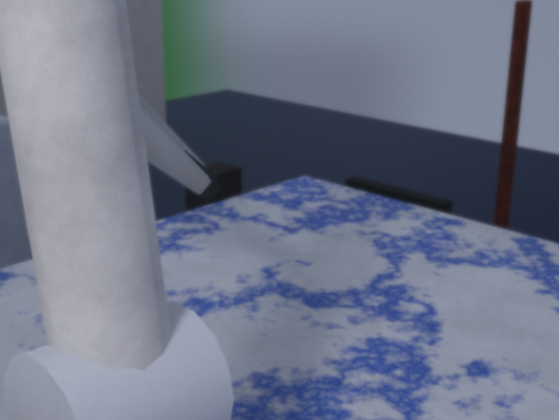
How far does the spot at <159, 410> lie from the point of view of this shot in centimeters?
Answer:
42.1 cm
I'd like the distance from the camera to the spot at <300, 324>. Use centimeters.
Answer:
83.8 cm
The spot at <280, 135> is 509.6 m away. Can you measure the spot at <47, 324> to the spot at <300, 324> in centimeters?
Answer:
44.2 cm
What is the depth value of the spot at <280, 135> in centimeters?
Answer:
That 509.6 m doesn't fit this picture. I'd estimate 509.6 cm.
